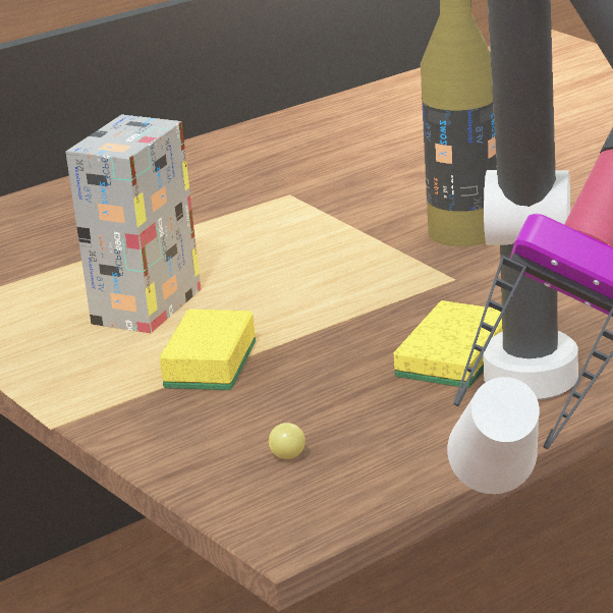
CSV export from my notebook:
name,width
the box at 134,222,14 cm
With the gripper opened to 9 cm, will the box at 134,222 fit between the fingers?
nope

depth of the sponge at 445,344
204 cm

